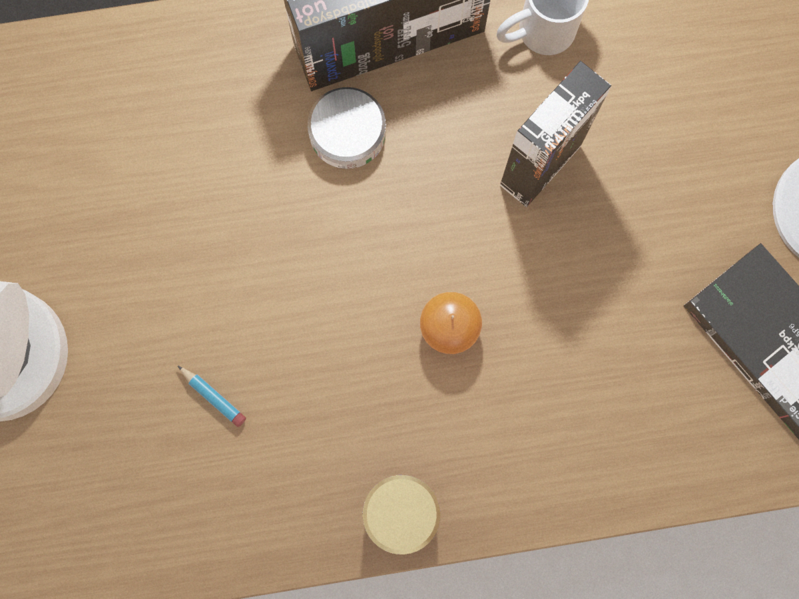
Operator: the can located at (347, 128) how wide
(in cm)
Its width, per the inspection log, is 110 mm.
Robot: 11 cm
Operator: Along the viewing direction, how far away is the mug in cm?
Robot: about 153.9 cm
